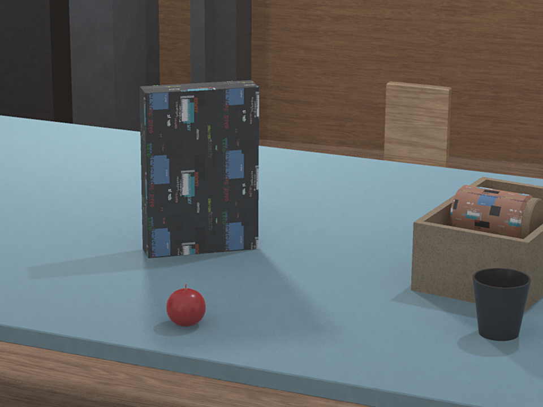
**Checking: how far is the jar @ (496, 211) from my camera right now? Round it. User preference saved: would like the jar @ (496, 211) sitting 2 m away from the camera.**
2.6 m.

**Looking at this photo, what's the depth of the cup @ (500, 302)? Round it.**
2.4 m.

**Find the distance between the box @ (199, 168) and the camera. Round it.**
2.7 m.

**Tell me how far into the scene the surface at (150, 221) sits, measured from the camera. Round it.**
2.7 m.

